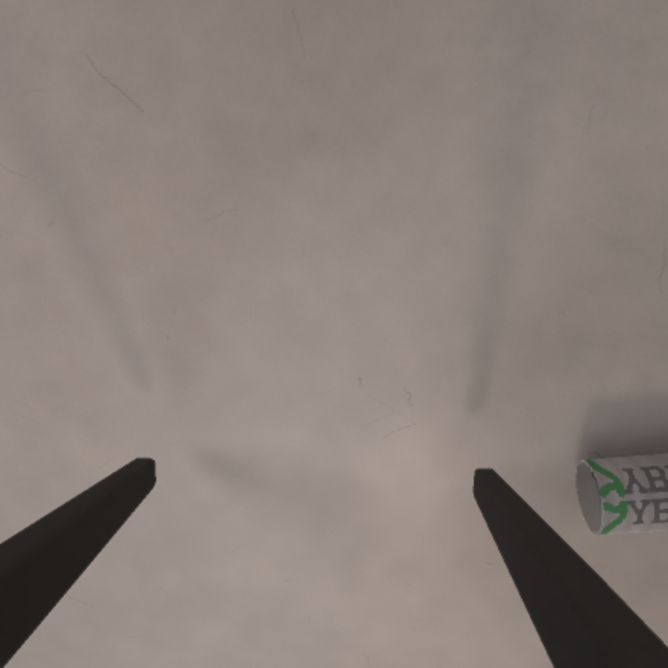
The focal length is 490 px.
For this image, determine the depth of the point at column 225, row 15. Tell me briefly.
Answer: Estimated at 97 millimetres.
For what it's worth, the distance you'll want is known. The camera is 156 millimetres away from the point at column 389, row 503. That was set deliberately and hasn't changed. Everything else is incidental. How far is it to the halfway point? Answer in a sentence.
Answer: It works out to 78 millimetres.
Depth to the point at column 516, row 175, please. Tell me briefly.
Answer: 104 millimetres from the camera.
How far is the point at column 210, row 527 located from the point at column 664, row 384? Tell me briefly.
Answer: Straight line: 148 millimetres.
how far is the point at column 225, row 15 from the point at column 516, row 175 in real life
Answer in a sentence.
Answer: It comes to 65 millimetres.
